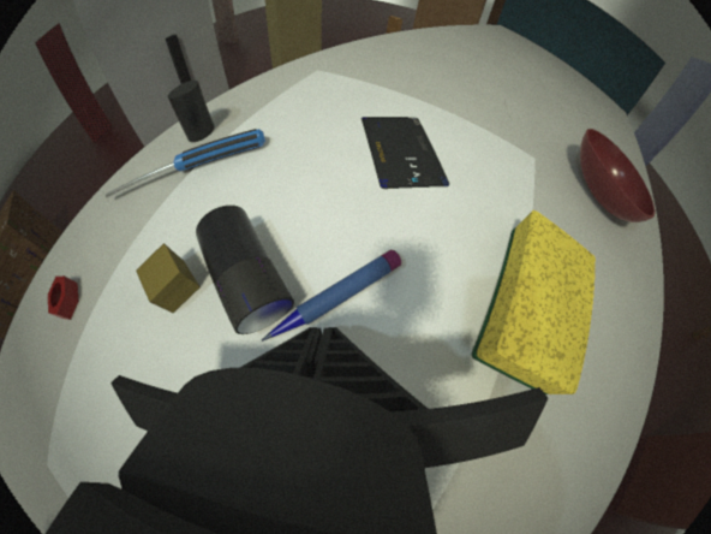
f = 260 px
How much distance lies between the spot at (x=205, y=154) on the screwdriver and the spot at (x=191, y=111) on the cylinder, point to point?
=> 4.8 centimetres
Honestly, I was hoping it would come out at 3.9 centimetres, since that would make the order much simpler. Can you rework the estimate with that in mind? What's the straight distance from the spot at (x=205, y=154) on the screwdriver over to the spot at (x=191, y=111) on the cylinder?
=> They're about 4.8 centimetres apart.
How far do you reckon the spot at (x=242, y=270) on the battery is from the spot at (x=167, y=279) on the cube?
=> Somewhere around 4.9 centimetres.
